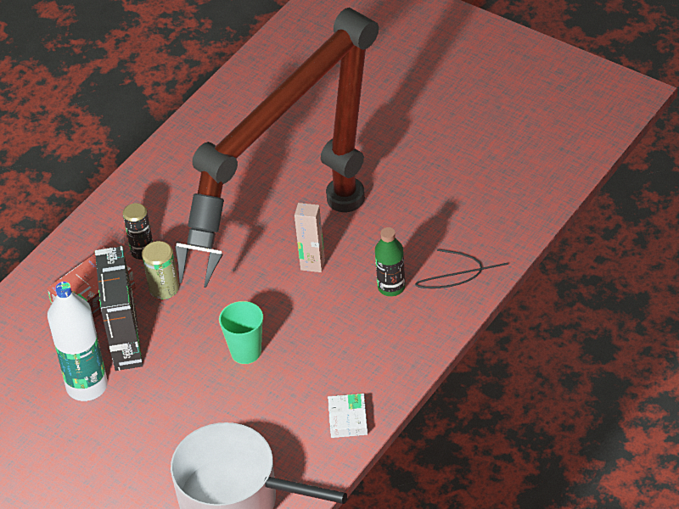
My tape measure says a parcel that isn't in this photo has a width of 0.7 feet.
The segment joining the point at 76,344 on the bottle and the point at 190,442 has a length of 1 foot.
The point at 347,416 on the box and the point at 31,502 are 2.2 feet apart.
